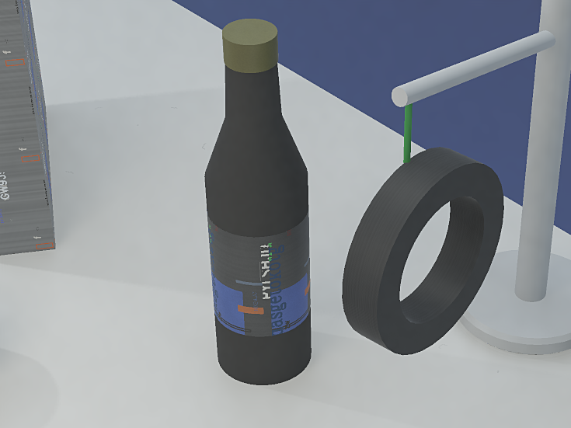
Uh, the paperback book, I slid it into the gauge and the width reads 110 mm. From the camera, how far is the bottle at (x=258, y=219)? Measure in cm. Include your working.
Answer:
Real span: about 5.8 cm
Edge pixels: (206, 203), (307, 200)
Span in the image = sqrt((307 - 206)^2 + (203 - 200)^2) = 101 px
Focal length: about 1450 px
Depth = focal length * real span / span in the image = 1450 * 5.8 / 101 = 83.3 cm
